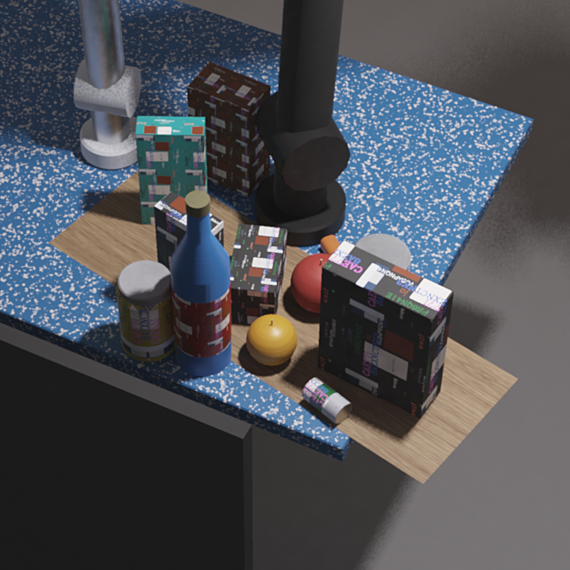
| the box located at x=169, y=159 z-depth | 232 centimeters. |
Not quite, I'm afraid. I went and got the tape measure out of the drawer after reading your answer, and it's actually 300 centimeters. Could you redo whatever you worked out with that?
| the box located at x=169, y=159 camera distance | 300 centimeters. |
